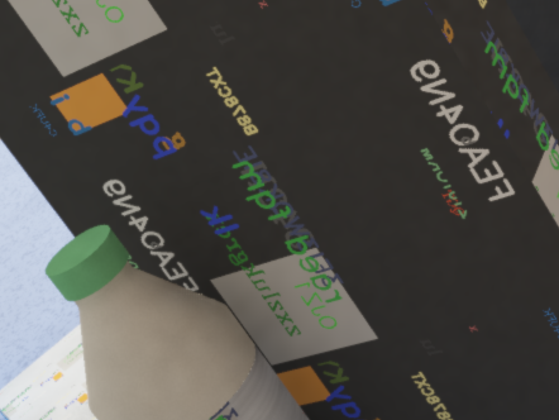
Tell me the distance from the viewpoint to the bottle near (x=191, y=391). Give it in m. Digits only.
0.536

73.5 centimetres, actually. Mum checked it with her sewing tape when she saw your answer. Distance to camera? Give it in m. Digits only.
0.735

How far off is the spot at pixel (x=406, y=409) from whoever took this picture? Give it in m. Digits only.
0.815

